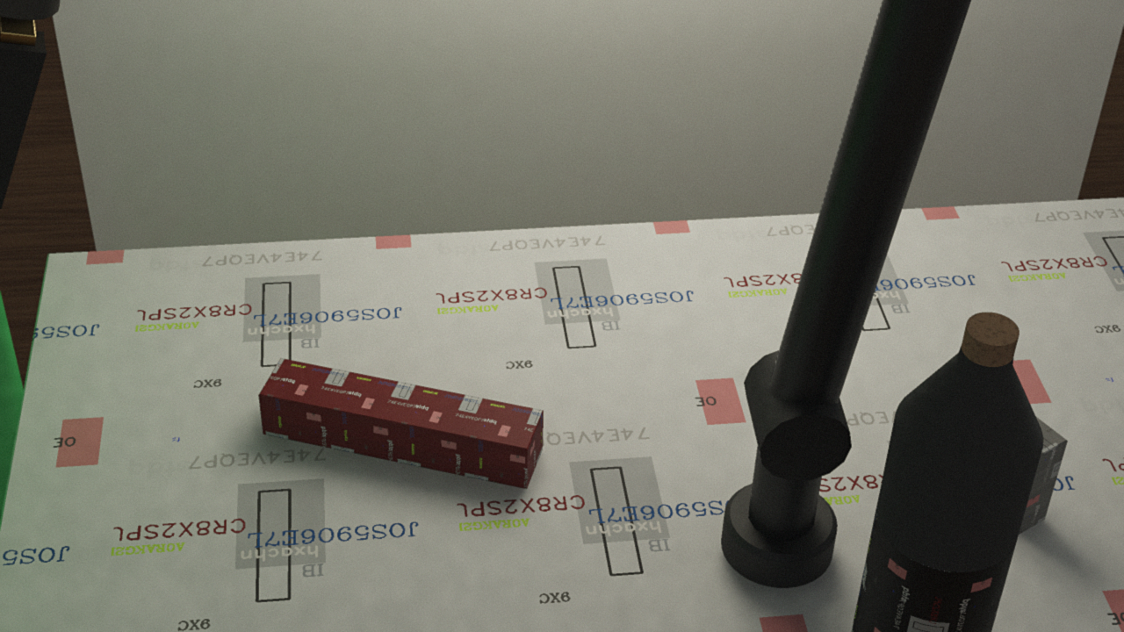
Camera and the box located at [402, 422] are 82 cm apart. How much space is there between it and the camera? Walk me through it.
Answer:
Distance = 82.0 cm (given)
So the depth is 82.0 cm.
